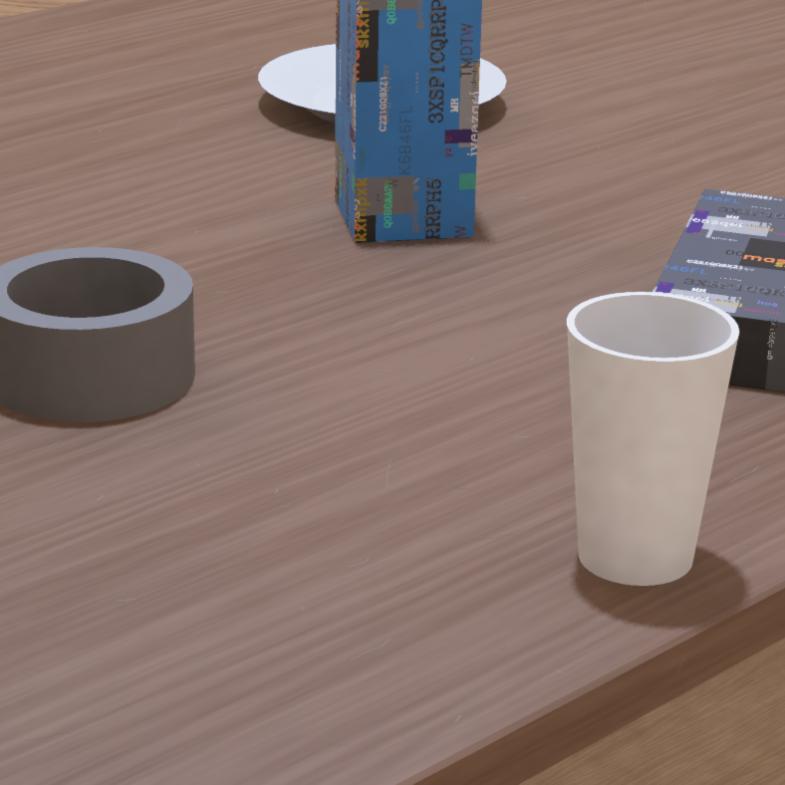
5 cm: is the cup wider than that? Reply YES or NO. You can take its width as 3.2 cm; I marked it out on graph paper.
NO
